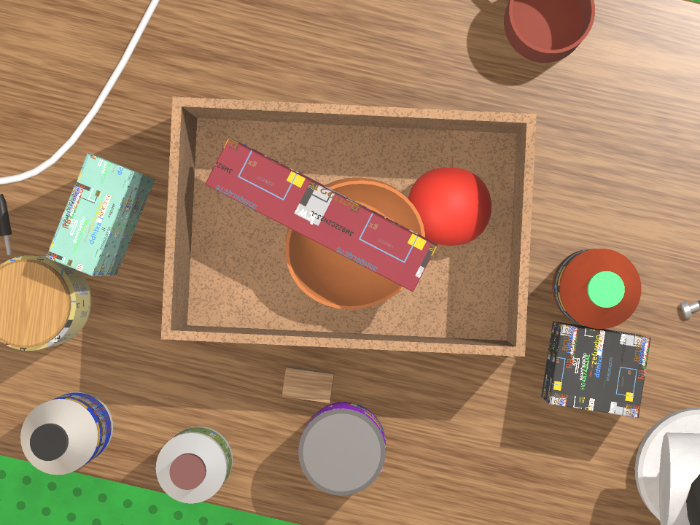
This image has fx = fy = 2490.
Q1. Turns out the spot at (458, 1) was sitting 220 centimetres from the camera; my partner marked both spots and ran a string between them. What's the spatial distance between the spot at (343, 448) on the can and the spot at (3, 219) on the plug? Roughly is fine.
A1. Straight line: 37 centimetres.

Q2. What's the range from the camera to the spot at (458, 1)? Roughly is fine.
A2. The answer is 220 centimetres.

